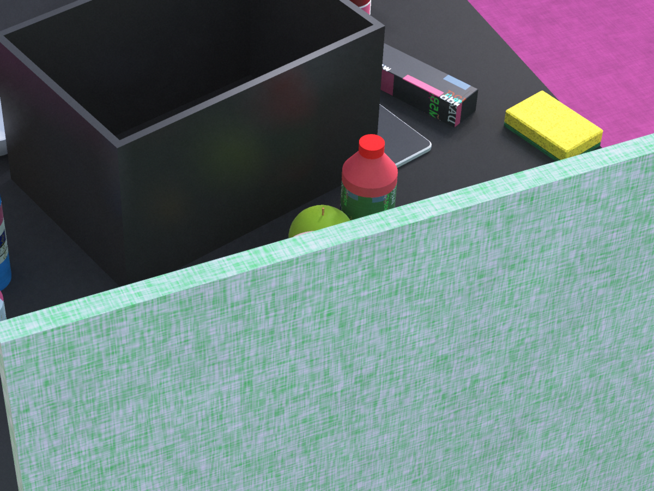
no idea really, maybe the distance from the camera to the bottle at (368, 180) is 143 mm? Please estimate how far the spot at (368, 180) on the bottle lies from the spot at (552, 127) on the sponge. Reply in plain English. Roughly 333 mm in a straight line.
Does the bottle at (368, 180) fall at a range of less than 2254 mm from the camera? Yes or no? yes
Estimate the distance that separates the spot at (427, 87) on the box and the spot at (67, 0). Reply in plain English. Around 557 mm.
